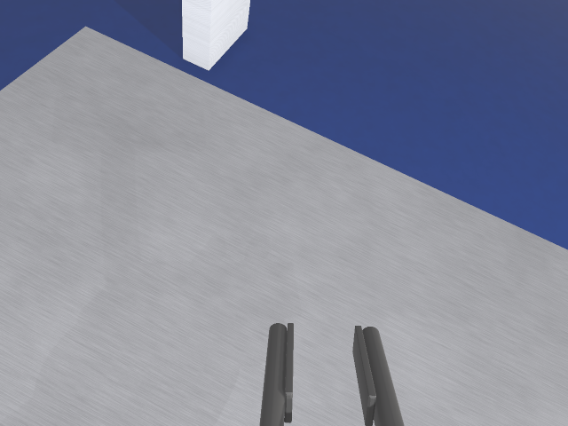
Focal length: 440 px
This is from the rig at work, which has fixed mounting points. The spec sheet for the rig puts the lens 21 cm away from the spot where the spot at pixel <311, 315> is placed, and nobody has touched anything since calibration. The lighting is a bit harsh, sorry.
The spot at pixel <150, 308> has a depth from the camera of 20 cm.
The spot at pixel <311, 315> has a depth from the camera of 21 cm.
